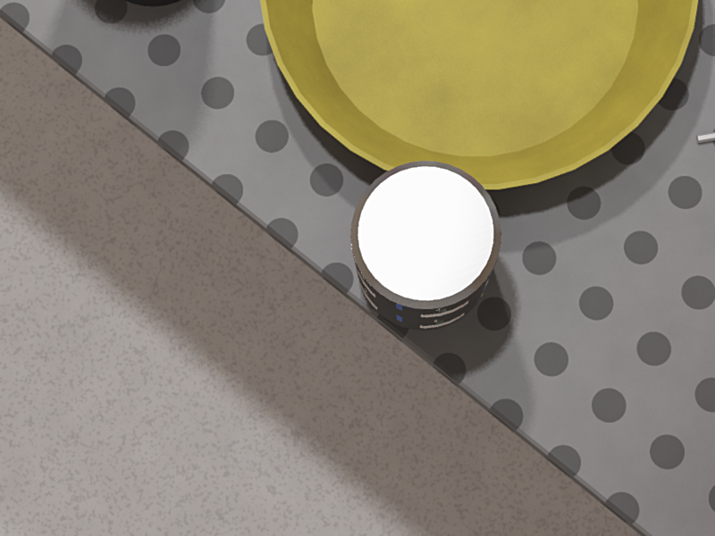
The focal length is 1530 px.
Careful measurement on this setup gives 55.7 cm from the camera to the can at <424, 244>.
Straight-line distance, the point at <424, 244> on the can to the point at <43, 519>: 76.9 cm.
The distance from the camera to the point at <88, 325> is 126.3 cm.
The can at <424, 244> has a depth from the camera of 55.7 cm.
